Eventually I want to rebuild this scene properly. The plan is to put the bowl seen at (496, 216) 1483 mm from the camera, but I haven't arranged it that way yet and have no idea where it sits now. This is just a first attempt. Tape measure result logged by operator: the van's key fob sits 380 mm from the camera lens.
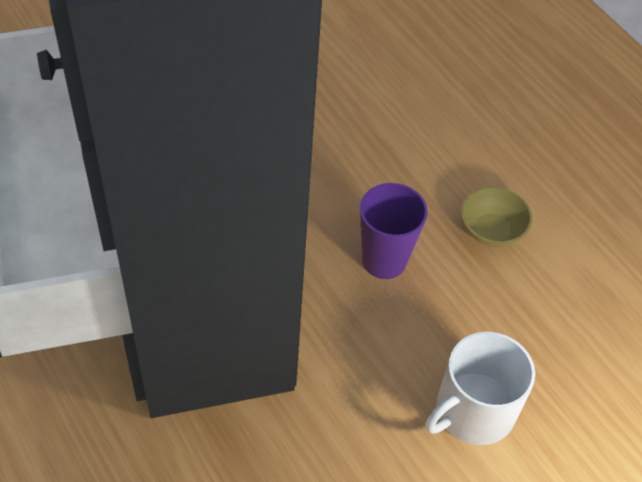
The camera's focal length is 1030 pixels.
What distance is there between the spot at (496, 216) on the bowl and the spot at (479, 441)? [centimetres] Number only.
31.7
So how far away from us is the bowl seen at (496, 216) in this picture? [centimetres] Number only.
131.5
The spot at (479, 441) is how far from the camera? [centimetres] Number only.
112.6
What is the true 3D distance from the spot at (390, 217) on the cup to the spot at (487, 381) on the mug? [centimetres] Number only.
22.8
